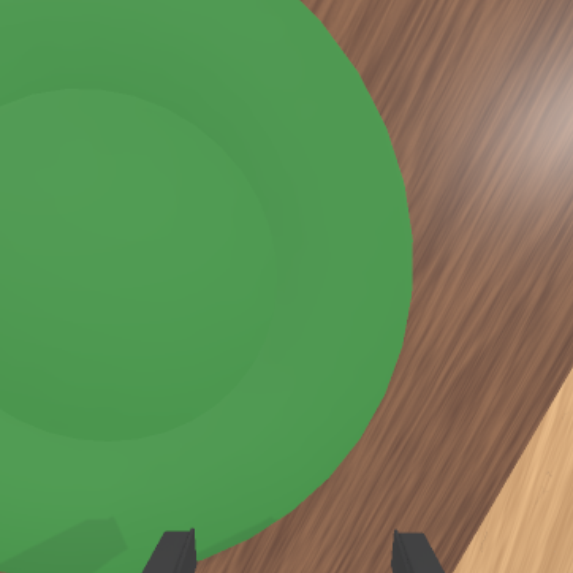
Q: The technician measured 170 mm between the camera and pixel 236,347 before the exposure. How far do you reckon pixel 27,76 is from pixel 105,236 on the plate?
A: I get 57 mm.
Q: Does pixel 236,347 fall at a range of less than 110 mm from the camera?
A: No.
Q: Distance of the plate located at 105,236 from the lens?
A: Depth: 163 mm.
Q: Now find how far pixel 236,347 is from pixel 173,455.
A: It comes to 51 mm.
